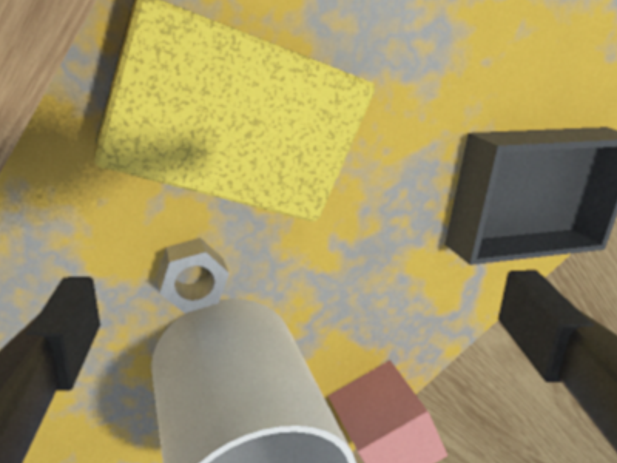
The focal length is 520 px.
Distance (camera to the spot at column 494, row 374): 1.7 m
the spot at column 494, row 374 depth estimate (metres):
1.7
